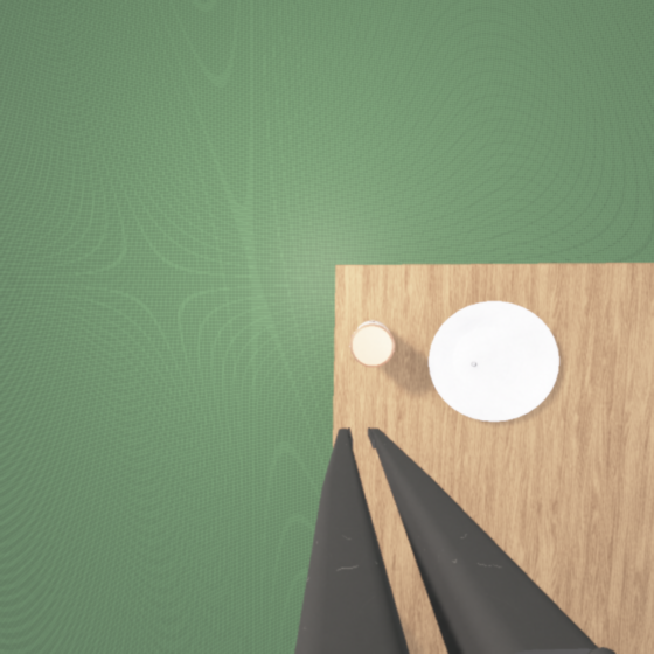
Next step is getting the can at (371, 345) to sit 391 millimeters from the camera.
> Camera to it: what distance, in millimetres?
433
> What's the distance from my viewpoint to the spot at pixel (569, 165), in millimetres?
1214
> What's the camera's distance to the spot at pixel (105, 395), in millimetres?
1639
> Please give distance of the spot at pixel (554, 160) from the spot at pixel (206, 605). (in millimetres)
2788
